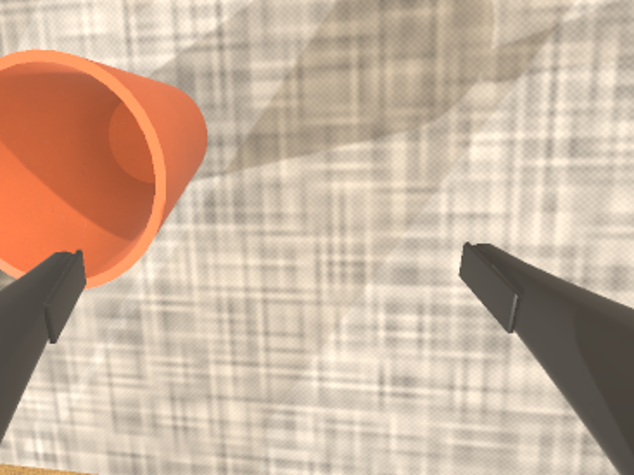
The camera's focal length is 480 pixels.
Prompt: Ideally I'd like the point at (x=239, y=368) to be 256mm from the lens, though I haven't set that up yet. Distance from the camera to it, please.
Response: ~232mm

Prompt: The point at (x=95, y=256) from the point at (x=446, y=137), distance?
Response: ~137mm

